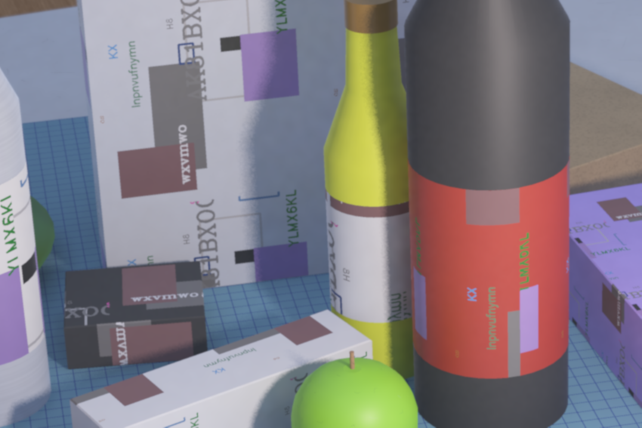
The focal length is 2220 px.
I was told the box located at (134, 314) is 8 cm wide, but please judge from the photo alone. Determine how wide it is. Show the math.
Distance ≈ 133.4 cm
Edges: (64, 320), (204, 309)
Span in pixels = √((204 - 64)² + (320 - 309)²) = 140 px
Real span = distance · span in pixels / focal length = 133.4 · 140 / 2220 = 8.4 cm
